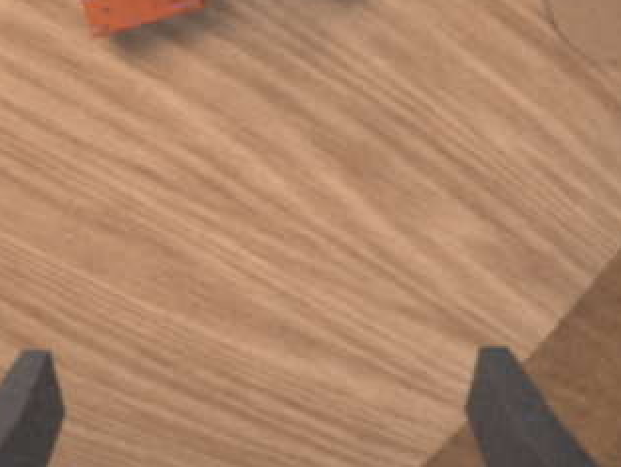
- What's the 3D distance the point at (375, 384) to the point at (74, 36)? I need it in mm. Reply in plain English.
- Somewhere around 325 mm.
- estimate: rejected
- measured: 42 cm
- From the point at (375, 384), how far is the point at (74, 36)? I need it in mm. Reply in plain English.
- Straight line: 420 mm.
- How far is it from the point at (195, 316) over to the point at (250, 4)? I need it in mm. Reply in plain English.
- It comes to 274 mm.
